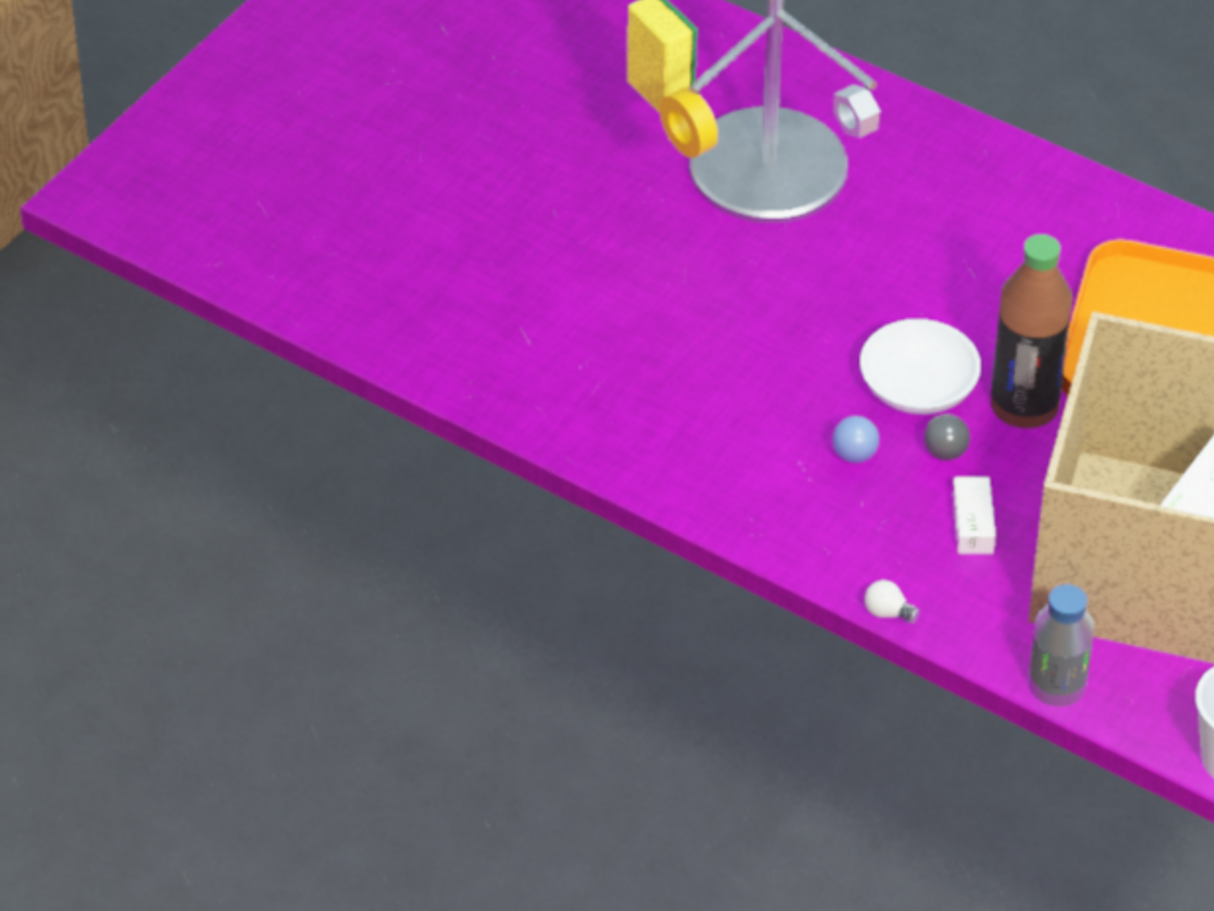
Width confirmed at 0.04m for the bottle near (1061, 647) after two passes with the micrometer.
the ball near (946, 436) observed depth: 2.98m
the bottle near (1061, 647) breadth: 0.04m
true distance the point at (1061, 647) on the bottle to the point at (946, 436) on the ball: 0.24m
